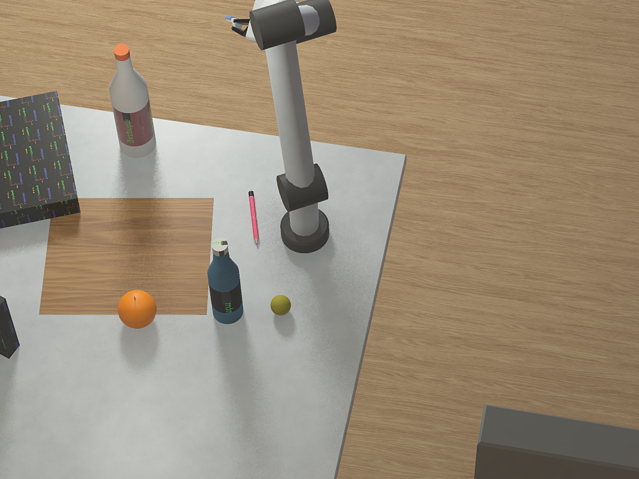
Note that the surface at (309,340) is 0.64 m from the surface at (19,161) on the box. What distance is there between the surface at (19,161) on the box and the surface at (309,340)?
0.64 m.
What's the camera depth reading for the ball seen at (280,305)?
3.24 m.
